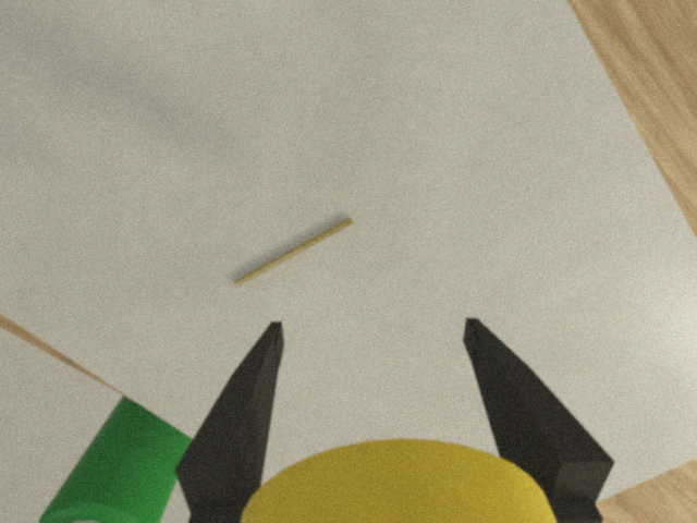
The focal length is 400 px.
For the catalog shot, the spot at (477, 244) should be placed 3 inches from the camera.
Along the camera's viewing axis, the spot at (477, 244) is 9 inches out.
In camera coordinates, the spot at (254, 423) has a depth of 5 inches.
